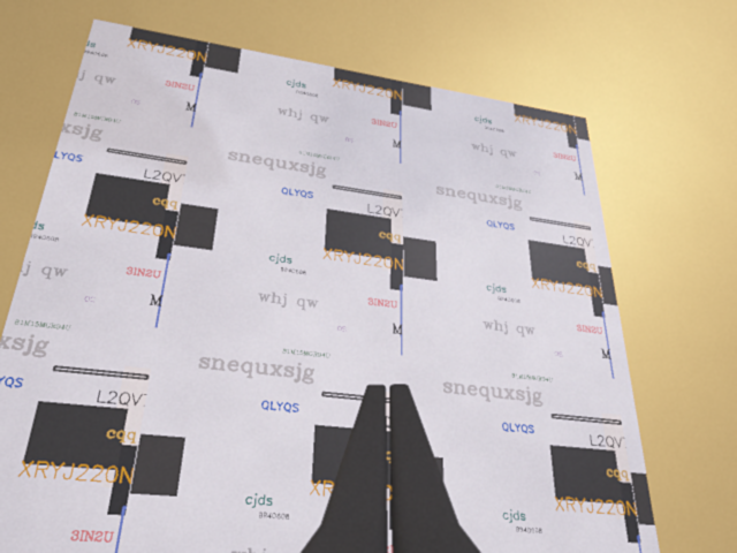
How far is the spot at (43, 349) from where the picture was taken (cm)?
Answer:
20.1 cm.
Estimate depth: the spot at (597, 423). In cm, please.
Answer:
23.6 cm.
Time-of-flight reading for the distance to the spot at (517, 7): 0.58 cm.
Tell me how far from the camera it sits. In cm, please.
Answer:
That 0.58 cm doesn't fit this picture. I'd estimate 32.9 cm.
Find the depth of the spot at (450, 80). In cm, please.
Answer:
29.5 cm.
